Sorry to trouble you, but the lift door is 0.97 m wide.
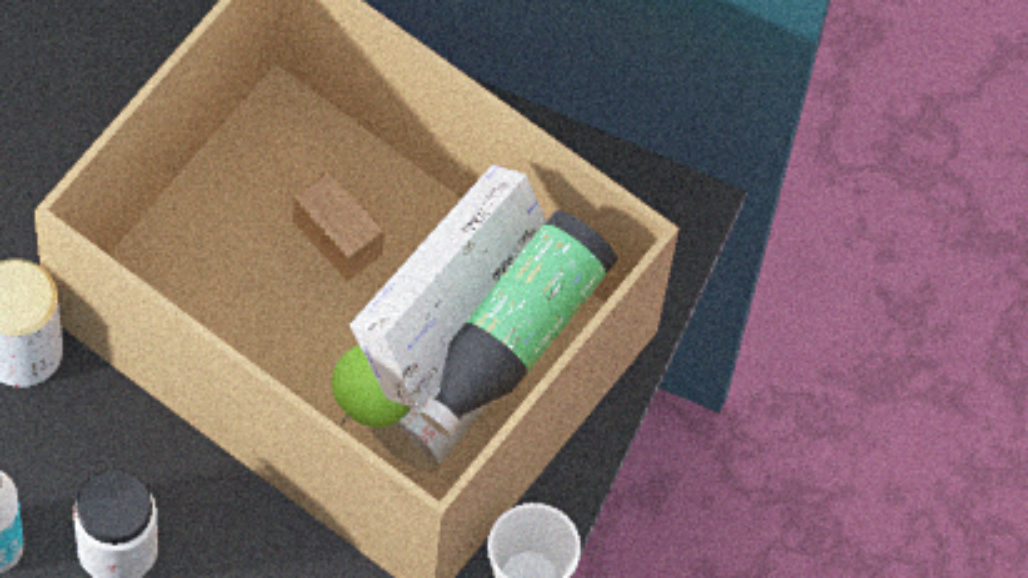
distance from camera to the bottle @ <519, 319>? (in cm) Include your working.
True span ≈ 6.0 cm
Edge pixels: (480, 302), (541, 351)
Span in the image = √((541 − 480)² + (351 − 302)²) = 78 px
Focal length ≈ 4790 px
Distance from the camera = focal length × true span / span in the image = 4790 × 6.0 / 78 = 368.5 cm
